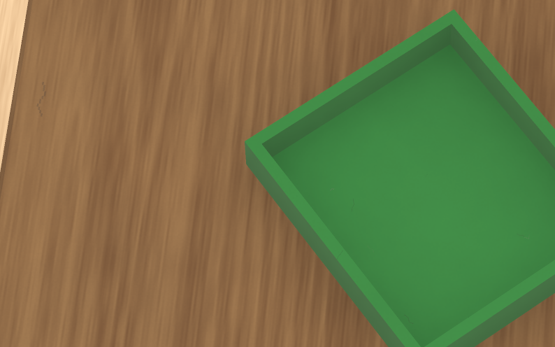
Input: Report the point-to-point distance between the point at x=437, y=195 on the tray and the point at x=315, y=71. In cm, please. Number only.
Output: 6.7
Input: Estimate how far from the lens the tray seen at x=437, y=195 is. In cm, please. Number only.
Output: 92.9
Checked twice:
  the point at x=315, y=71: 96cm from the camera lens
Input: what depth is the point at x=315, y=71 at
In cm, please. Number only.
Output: 96
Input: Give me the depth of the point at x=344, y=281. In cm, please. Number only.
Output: 91.5
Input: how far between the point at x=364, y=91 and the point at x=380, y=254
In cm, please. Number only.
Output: 6.1
